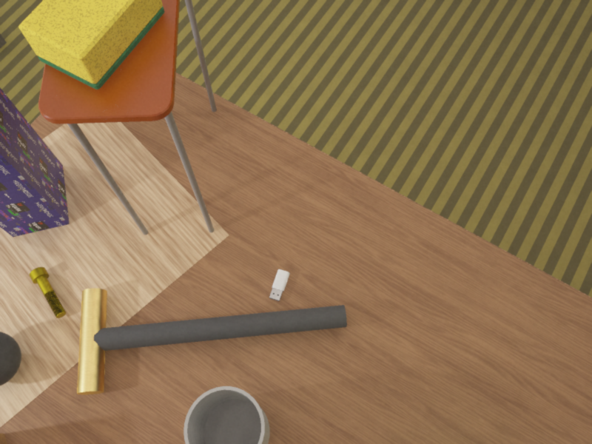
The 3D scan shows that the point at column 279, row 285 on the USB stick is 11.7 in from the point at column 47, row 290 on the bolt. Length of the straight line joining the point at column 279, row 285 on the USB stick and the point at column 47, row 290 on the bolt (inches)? 11.7 in
